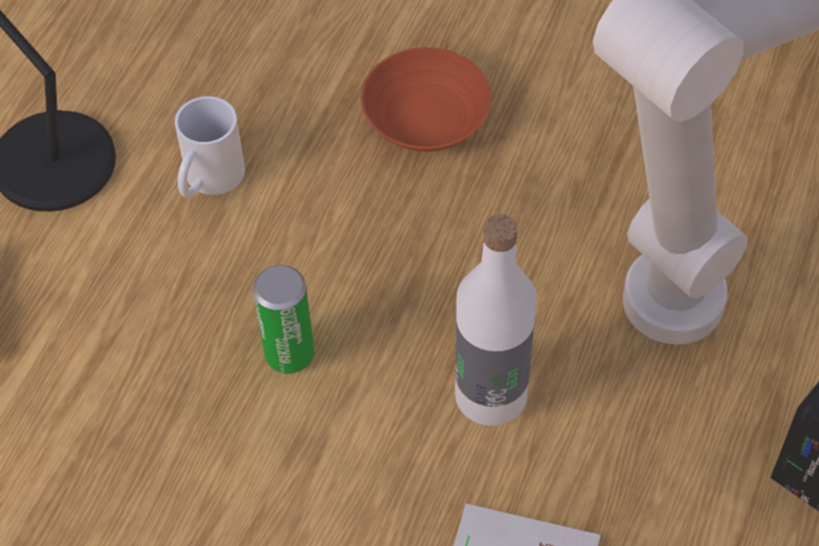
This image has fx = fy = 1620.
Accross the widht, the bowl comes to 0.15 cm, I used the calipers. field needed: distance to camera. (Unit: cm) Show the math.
0.15 cm can't be right, so I'll go by the picture.
True span ≈ 15.0 cm
Opposite edges: (361, 99), (491, 99)
Apparent span = 491 − 361 = 130 px
Depth = focal length × true span / apparent span = 1620 × 15.0 / 130 = 186.9 cm
